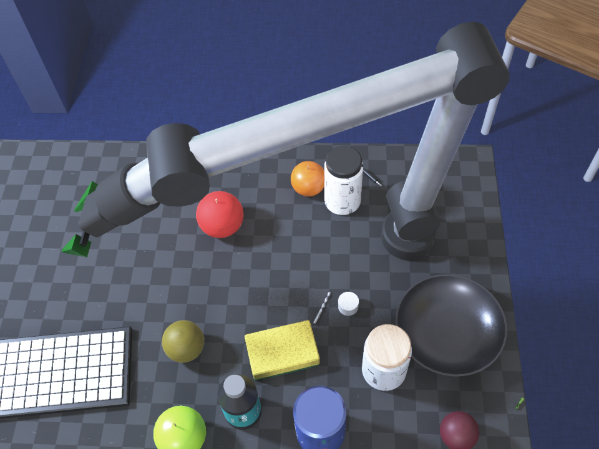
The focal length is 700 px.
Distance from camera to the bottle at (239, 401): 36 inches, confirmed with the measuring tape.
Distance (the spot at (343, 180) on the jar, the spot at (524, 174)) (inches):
51
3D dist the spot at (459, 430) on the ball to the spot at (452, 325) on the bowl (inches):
7
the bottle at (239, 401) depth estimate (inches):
36
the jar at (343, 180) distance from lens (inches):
43
